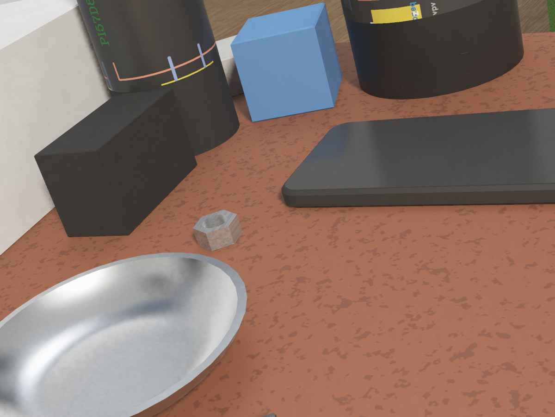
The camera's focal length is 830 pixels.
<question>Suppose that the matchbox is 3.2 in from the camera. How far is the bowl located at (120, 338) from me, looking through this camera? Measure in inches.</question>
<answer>~11.1 in</answer>
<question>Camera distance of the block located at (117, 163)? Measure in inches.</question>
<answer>~14 in</answer>
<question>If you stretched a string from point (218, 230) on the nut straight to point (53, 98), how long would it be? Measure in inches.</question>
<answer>~5.5 in</answer>
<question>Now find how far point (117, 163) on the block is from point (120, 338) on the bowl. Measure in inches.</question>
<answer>~3.9 in</answer>
